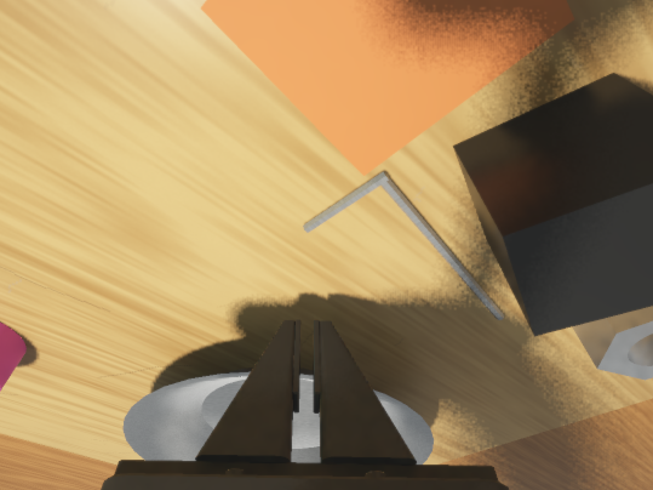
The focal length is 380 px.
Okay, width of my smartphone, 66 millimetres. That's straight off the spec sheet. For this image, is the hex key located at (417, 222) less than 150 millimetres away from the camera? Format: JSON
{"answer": true}
